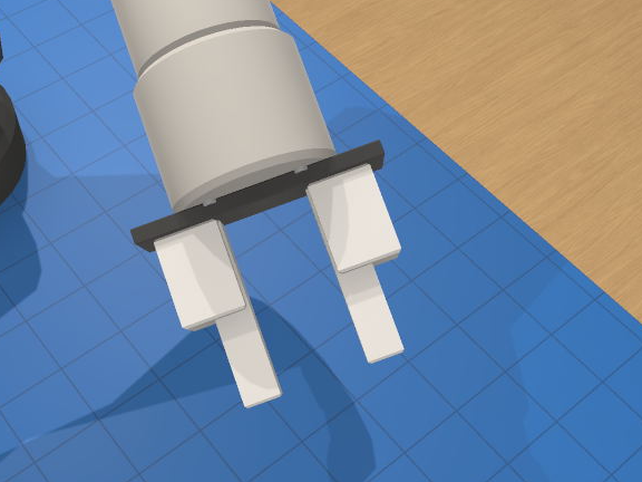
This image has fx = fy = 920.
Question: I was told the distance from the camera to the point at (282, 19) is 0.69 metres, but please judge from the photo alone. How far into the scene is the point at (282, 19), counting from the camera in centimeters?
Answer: I'd say 60.5 cm.

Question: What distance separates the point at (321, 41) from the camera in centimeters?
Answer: The depth is 179.4 cm.

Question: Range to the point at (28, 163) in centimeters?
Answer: It's about 52.5 cm away.

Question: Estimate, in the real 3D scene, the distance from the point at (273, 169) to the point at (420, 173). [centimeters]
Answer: Approximately 23.6 cm.

